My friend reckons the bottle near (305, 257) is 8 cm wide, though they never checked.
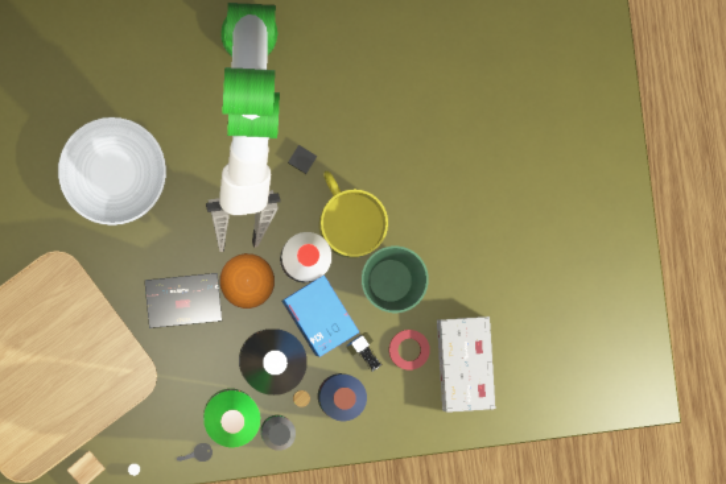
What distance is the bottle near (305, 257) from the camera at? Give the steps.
Actual size ~ 6.8 cm
Opposite edges: (280, 257), (330, 257)
Apparent size = 330 - 280 = 50 px
Focal length ~ 3240 px
Depth = focal length * actual size / apparent size = 3240 * 6.8 / 50 = 440.6 cm
